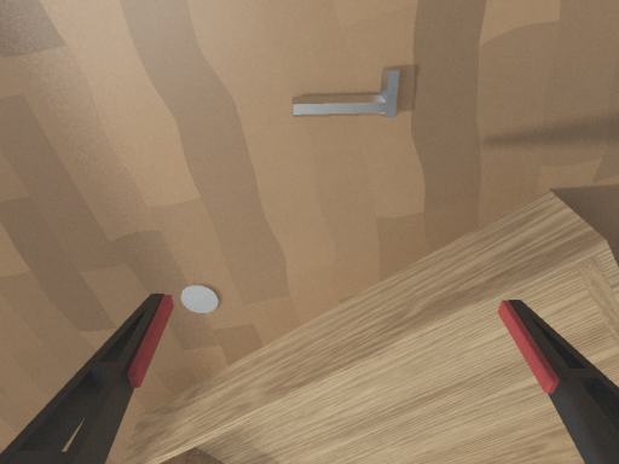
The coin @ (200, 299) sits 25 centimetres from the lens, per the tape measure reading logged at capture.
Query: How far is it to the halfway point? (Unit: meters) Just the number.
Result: 0.125
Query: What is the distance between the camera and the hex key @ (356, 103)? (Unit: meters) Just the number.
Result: 0.178
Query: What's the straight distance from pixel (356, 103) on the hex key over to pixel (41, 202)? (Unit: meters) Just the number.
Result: 0.177
